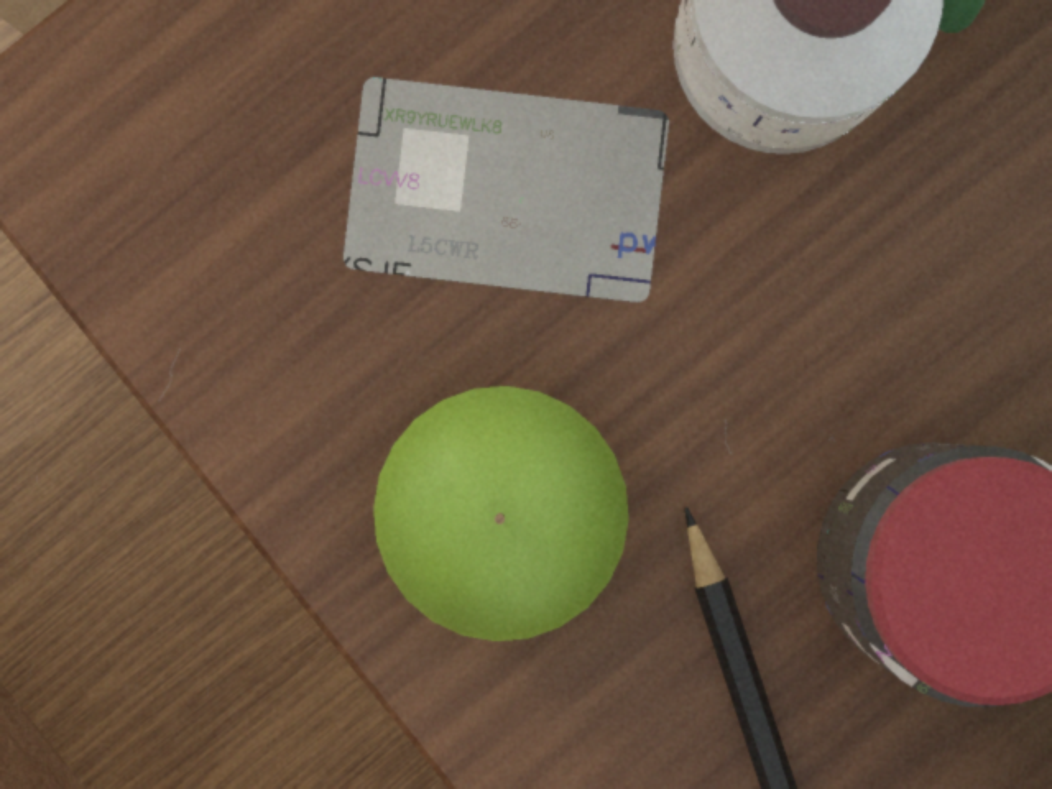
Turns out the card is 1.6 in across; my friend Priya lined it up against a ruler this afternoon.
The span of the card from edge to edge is 1.6 in.
